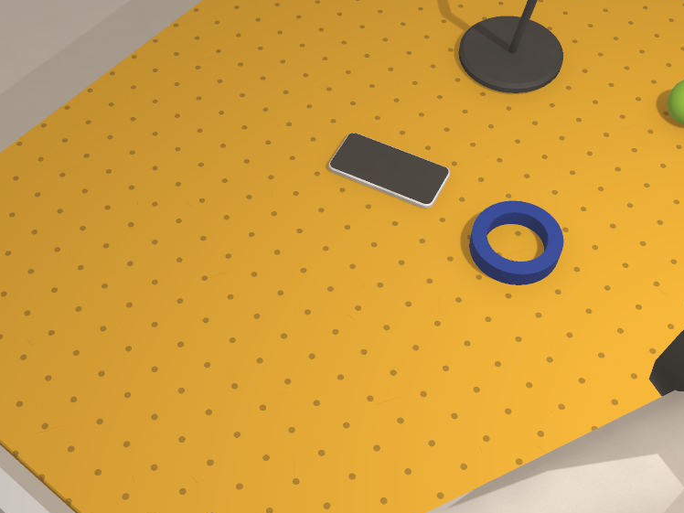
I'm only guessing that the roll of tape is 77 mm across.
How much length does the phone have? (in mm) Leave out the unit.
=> 152
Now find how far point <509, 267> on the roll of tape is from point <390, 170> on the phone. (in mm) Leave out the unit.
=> 218
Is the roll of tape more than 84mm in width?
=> yes
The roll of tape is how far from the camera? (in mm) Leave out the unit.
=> 1084
